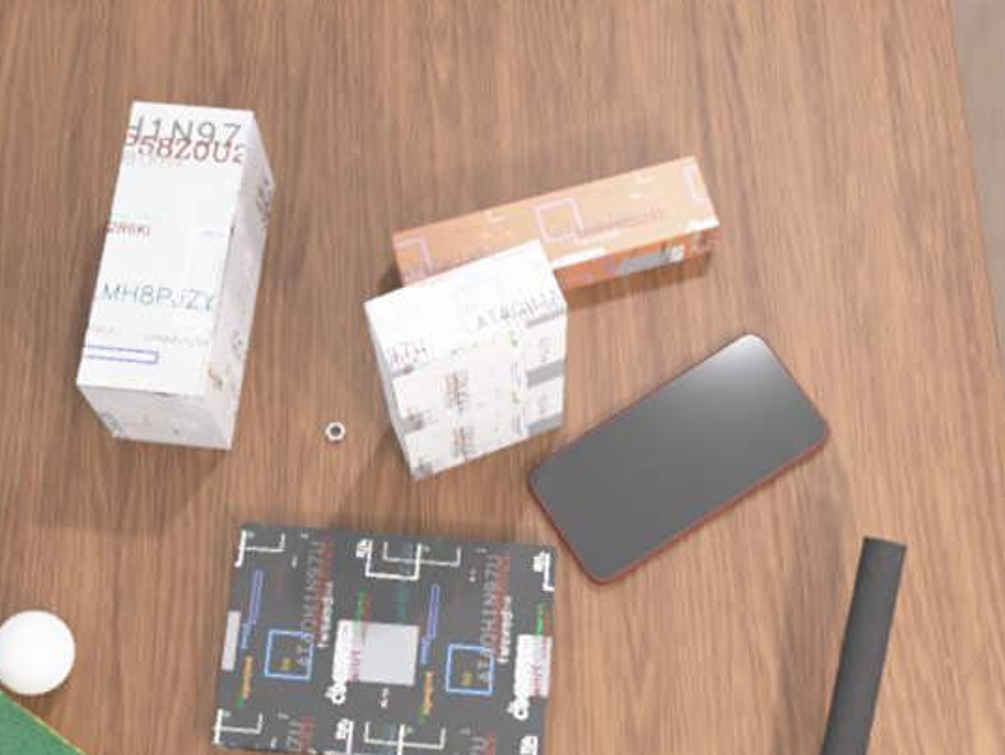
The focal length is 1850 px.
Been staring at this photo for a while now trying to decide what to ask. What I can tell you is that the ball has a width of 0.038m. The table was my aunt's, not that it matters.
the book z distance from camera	0.882m
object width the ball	0.038m
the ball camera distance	0.867m
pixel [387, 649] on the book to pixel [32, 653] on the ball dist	0.167m
